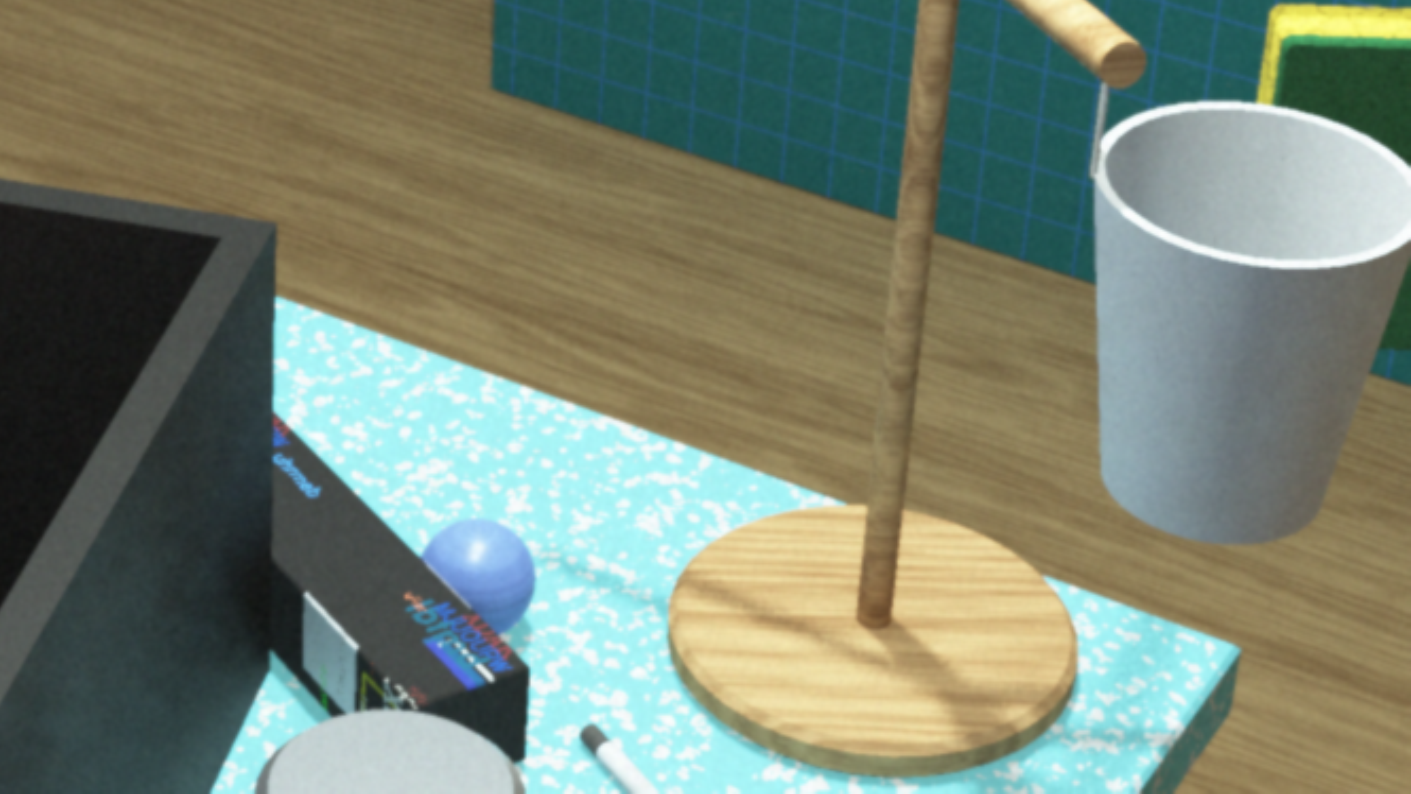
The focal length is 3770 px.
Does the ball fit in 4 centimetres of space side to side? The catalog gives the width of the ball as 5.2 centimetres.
nope
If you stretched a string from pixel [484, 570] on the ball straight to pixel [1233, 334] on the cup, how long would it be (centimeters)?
approx. 42 centimetres
